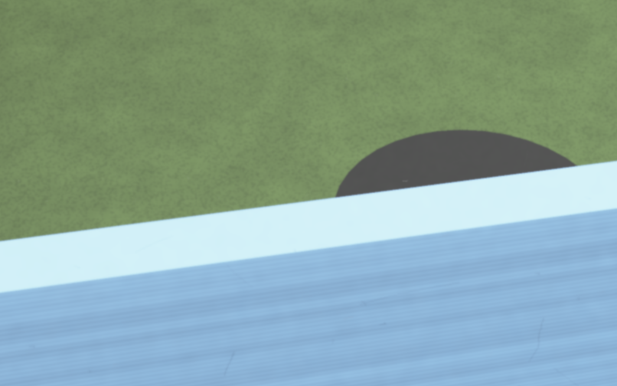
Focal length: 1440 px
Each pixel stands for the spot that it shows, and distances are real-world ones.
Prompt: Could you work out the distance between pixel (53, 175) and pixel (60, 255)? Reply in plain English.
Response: Measured point to point, pixel (53, 175) and pixel (60, 255) are 1.516 m apart.

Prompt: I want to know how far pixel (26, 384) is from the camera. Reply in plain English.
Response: The camera is separated from pixel (26, 384) by 0.154 m.

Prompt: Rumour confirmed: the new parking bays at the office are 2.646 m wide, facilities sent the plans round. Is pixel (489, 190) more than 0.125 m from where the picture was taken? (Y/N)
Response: Y

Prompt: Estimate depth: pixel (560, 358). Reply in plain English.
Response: Seen from the camera, pixel (560, 358) lies at a depth of 0.169 m.

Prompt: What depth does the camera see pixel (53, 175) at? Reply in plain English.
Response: Seen from the camera, pixel (53, 175) lies at a depth of 1.642 m.

